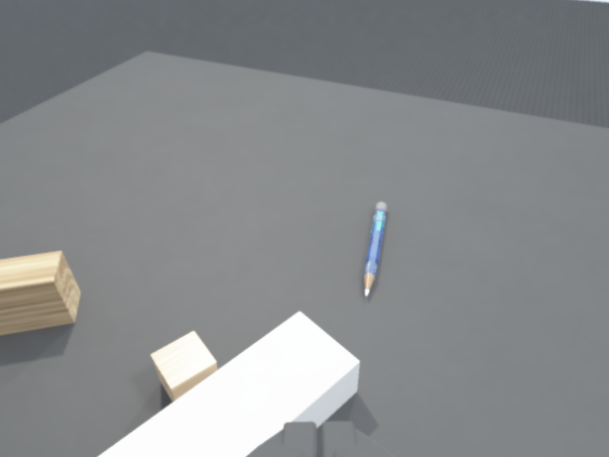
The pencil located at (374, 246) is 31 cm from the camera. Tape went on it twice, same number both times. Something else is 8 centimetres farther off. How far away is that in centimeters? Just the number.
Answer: 39
